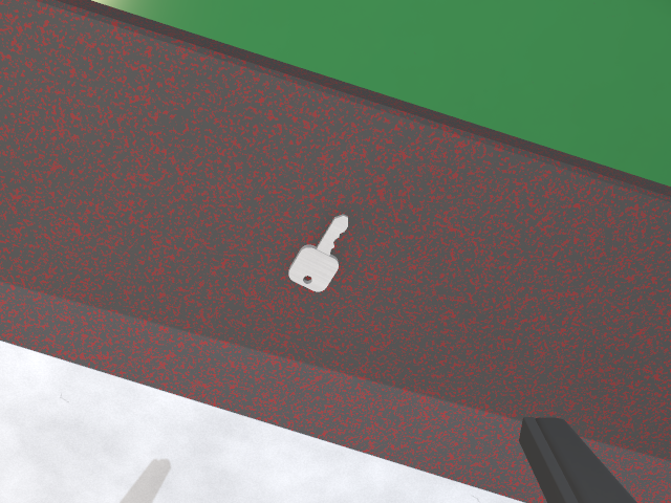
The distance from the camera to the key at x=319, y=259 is 0.265 meters.
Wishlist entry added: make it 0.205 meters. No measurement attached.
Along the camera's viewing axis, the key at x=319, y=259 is 0.265 meters out.
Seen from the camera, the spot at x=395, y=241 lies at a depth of 0.266 meters.
